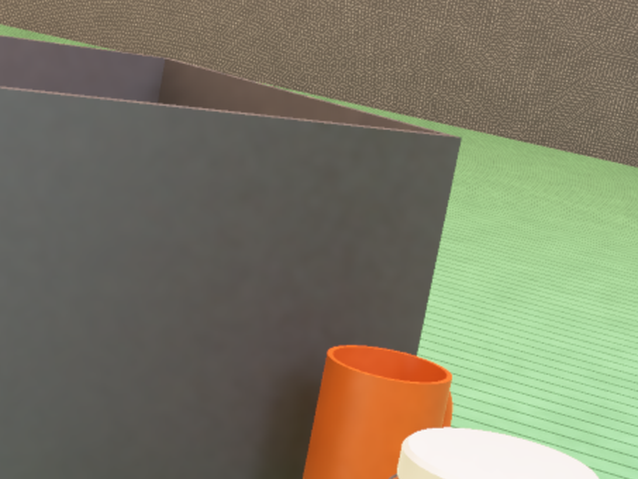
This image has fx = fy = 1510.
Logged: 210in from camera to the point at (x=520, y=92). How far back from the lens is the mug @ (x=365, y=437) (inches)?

Approximately 42.7in

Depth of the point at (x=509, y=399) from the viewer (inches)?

Approximately 64.2in

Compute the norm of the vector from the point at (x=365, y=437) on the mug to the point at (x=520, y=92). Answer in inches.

Approximately 171.4in

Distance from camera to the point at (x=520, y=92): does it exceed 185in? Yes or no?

Yes

